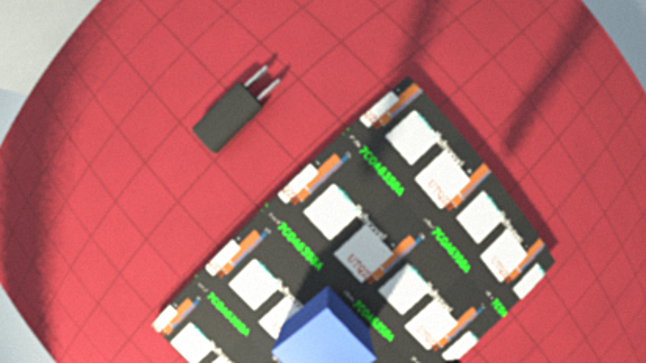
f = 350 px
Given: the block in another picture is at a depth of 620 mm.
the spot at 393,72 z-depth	224 mm
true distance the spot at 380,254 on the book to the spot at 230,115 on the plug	129 mm
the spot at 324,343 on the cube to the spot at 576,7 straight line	329 mm
